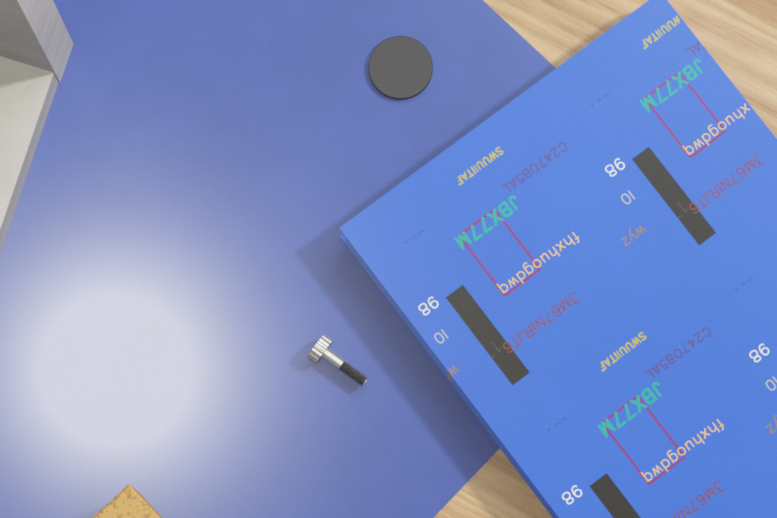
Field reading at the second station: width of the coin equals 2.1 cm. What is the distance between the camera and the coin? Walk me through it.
Actual size ≈ 2.1 cm (given)
Opposite edges: (368, 67), (432, 67)
Size in the image = 432 − 368 = 64 px
Focal length ≈ 2590 px
Distance from the camera = focal length × actual size / size in the image = 2590 × 2.1 / 64 = 85.0 cm
